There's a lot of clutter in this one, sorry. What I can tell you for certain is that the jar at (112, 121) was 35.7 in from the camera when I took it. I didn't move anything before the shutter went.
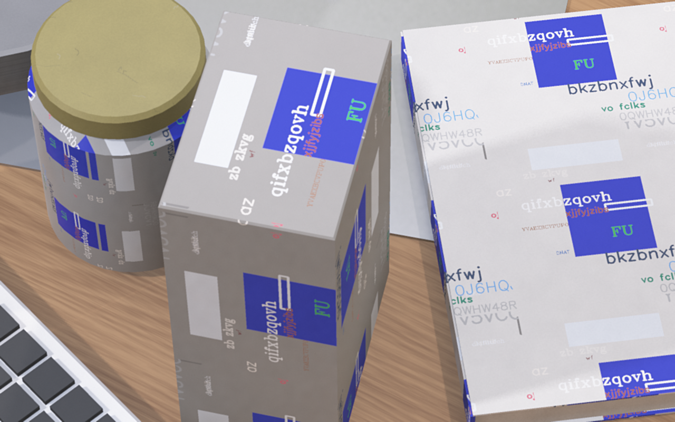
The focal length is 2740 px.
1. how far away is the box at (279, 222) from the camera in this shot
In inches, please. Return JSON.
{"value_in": 32.7}
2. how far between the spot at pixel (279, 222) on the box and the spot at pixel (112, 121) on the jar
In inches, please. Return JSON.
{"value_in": 4}
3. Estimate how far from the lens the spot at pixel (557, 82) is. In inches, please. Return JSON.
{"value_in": 39.8}
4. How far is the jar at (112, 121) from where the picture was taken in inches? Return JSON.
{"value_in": 35.7}
